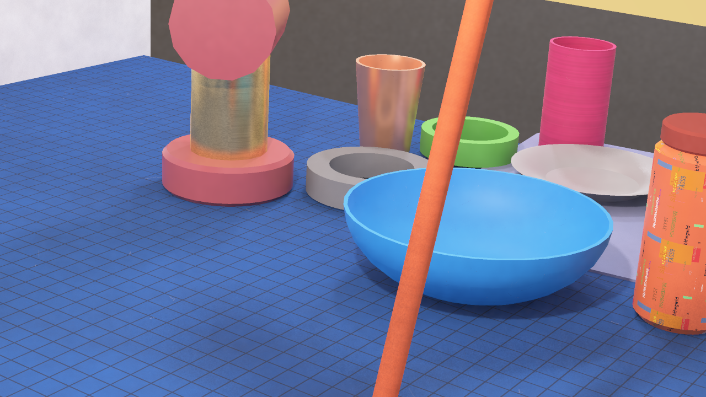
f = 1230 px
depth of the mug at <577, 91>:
121.4 centimeters
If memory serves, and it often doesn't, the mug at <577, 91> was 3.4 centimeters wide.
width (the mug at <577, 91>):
6.5 centimeters
